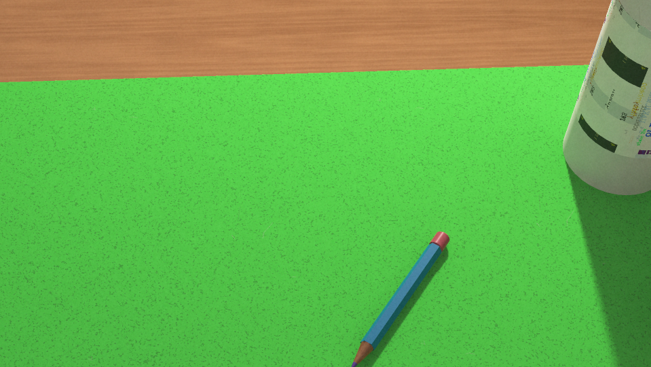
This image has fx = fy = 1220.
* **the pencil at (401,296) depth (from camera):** 31 in
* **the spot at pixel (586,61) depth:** 72.7 in
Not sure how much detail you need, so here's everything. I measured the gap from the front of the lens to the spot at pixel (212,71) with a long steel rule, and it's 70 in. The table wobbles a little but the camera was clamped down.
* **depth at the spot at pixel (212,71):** 70 in
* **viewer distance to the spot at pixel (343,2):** 74.4 in
